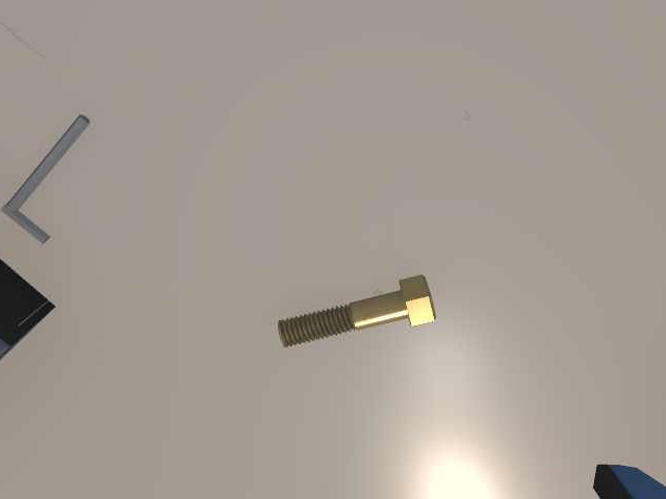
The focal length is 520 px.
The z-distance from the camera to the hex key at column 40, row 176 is 165 mm.
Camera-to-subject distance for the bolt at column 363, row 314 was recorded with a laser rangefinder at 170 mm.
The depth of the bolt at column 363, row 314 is 170 mm.
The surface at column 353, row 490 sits 209 mm from the camera.
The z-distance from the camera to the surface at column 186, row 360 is 189 mm.
